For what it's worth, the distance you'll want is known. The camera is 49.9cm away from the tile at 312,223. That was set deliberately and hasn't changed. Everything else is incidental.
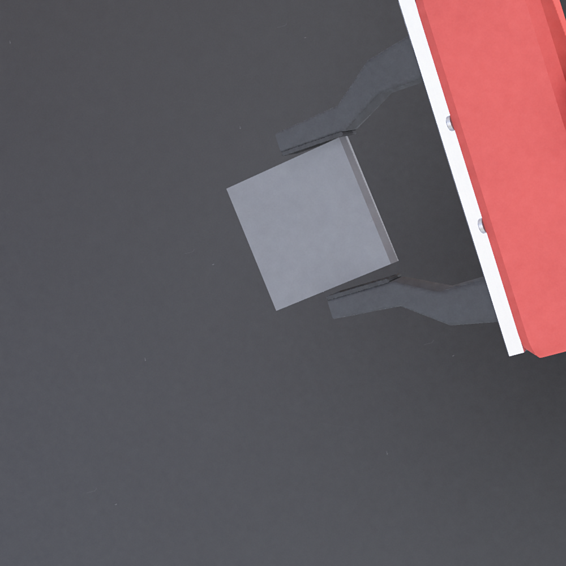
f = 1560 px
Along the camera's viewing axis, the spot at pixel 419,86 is 146cm out.
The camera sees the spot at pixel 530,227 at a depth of 45.9cm.
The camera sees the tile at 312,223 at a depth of 49.9cm.
